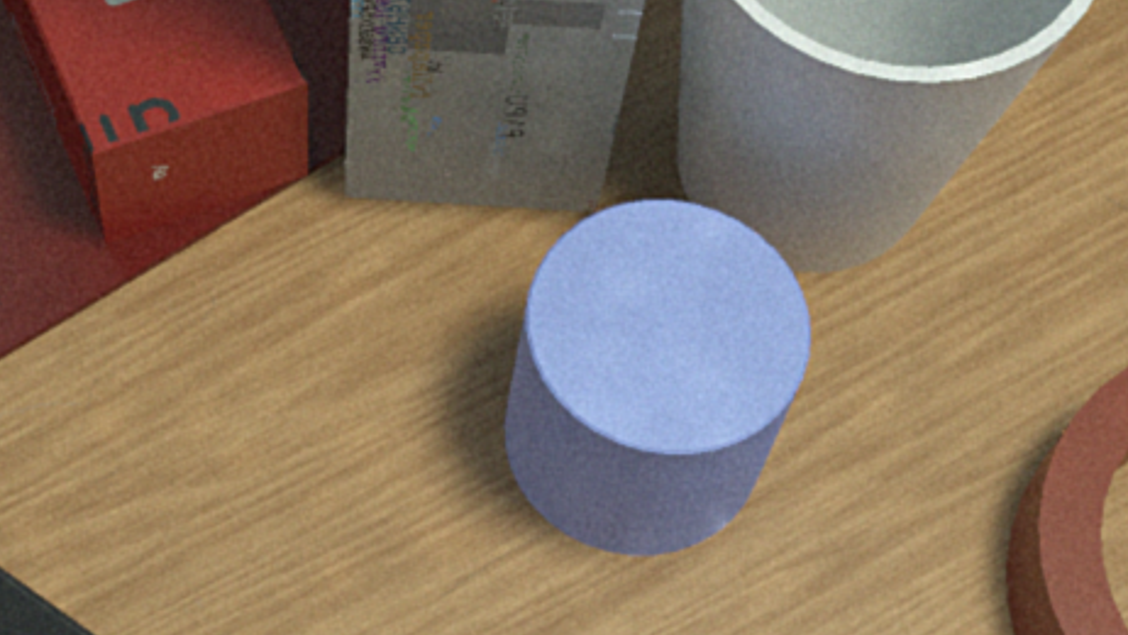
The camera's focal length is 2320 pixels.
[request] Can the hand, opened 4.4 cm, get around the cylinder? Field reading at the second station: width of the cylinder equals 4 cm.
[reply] Yes
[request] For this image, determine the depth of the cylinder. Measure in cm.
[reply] 33.7 cm
